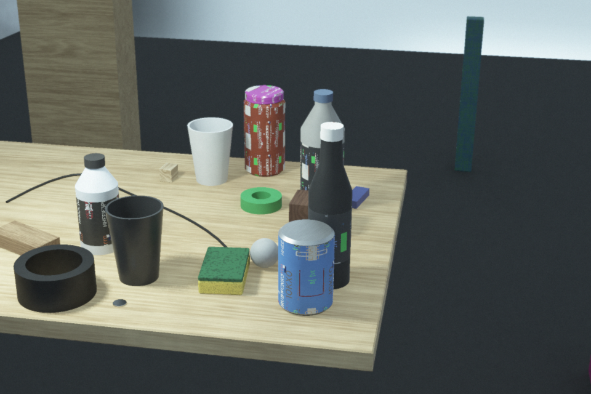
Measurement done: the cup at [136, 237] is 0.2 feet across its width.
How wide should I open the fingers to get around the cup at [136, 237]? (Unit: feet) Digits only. 0.2
